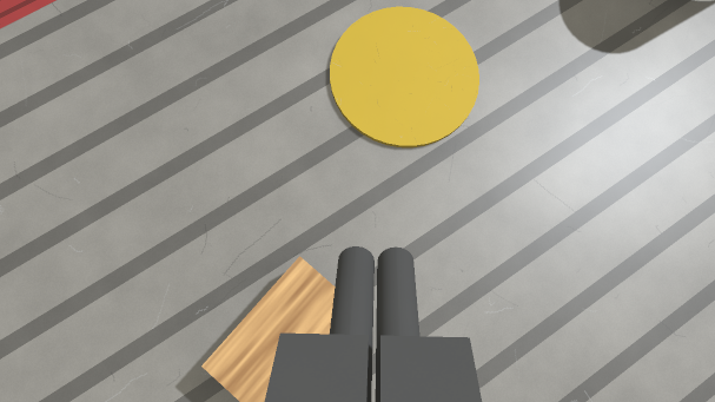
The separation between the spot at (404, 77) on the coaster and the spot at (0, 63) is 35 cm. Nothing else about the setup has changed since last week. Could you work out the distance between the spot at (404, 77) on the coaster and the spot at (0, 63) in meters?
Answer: 0.35 m
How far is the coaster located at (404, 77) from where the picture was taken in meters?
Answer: 0.498 m
